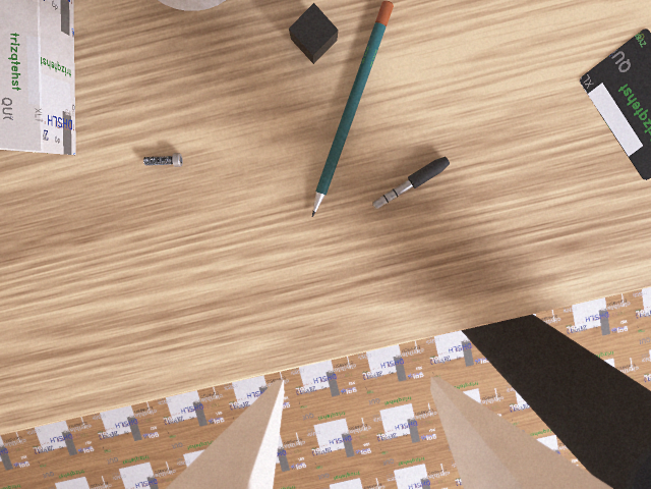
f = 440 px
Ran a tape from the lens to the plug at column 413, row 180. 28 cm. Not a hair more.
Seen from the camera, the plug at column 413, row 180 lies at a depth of 28 cm.
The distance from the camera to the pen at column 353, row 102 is 27.4 cm.
